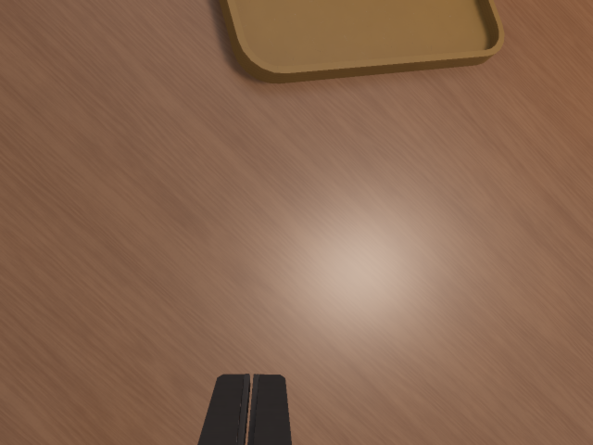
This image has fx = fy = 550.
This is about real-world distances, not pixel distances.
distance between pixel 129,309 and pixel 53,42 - 0.143 metres
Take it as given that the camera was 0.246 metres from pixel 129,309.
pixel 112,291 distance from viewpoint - 0.246 metres
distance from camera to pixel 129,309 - 0.246 metres
